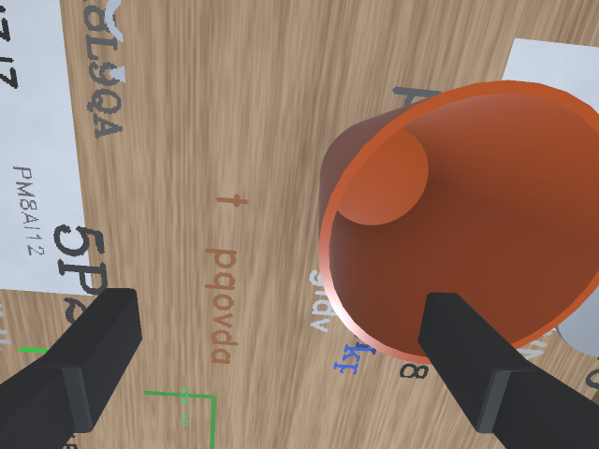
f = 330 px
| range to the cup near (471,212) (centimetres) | 15.5 |
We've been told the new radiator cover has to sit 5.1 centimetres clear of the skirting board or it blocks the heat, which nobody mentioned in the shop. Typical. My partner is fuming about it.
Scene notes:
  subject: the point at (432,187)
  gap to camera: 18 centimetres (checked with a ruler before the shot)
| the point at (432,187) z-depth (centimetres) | 18 |
